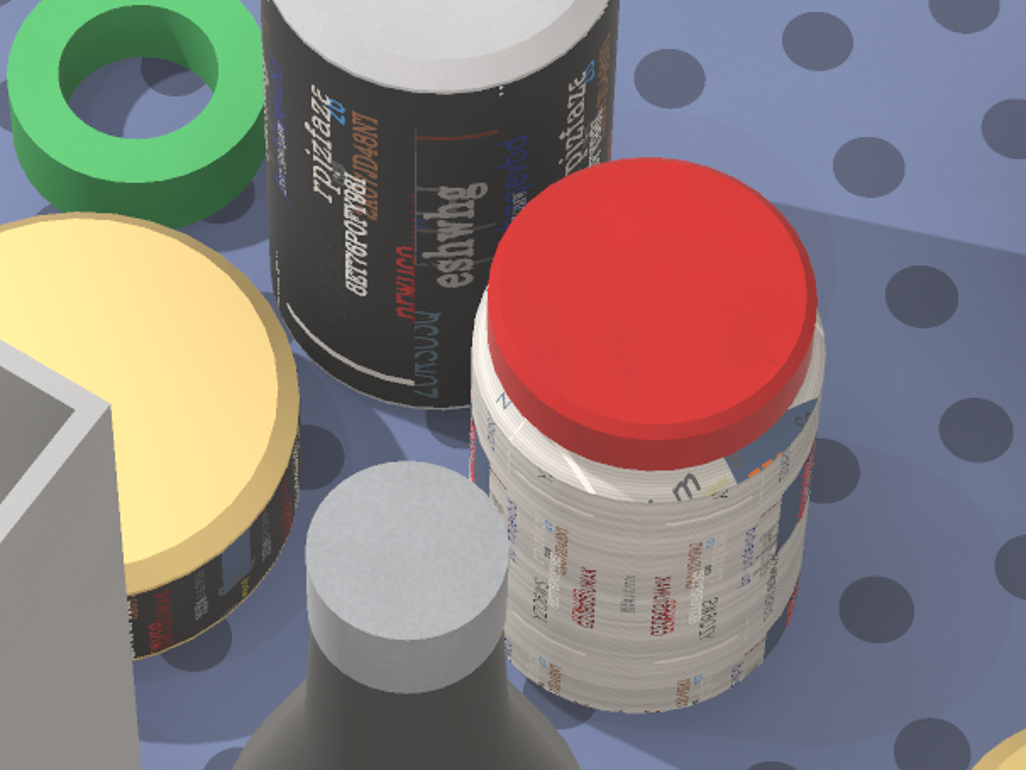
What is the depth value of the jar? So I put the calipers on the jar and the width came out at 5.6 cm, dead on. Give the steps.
True size: about 5.6 cm (from the question)
Endpoints: (471, 418), (813, 452)
Size in the image = sqrt((813 - 471)^2 + (452 - 418)^2) = 344 px
Focal length: about 5820 px
Distance = focal length * true size / size in the image = 5820 * 5.6 / 344 = 94.7 cm
